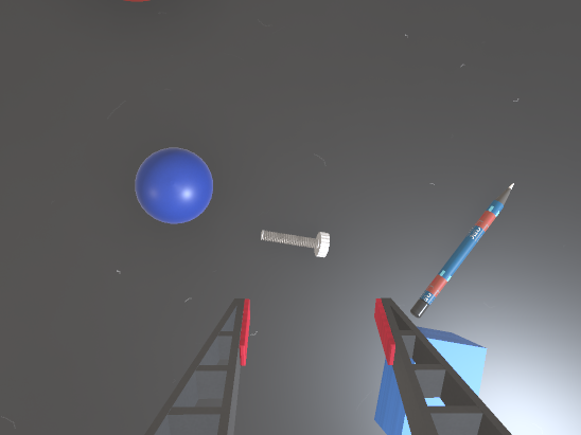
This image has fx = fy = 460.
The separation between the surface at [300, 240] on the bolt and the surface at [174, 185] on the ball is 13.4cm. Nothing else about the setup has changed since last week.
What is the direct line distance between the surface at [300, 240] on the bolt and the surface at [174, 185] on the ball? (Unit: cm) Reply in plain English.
Taking depth into account, the surface at [300, 240] on the bolt and the surface at [174, 185] on the ball are 13.4cm apart.
